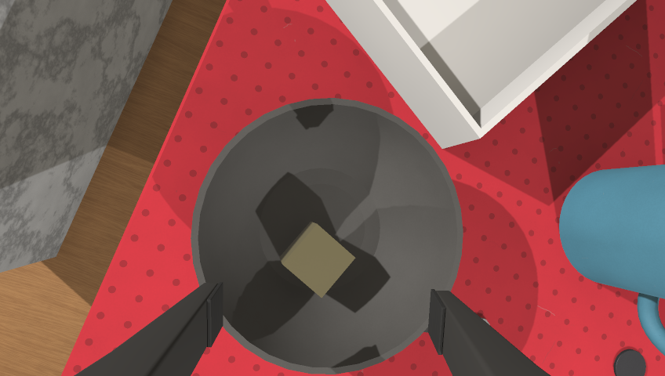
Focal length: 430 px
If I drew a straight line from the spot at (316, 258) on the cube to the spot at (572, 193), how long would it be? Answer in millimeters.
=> approx. 169mm
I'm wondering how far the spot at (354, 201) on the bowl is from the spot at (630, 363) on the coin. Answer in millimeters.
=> approx. 207mm
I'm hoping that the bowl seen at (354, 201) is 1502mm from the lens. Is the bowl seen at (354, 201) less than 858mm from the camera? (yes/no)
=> yes
